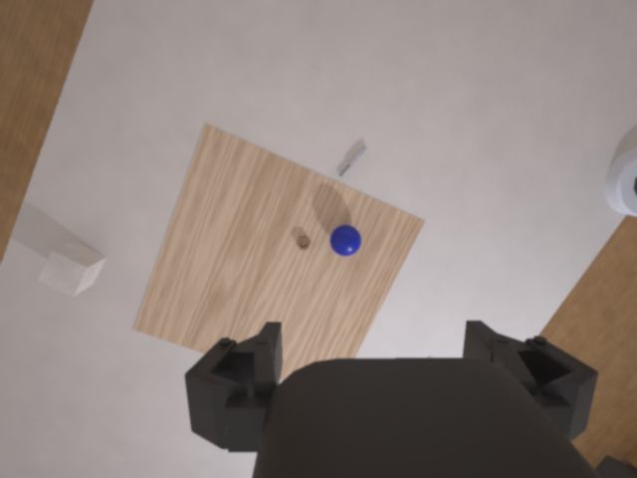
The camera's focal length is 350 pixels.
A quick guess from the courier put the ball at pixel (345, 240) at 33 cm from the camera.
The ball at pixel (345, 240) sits 41.4 cm from the camera.
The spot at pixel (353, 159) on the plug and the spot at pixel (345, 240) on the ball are 10 cm apart.
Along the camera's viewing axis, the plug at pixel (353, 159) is 42.4 cm out.
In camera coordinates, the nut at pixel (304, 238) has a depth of 44.2 cm.
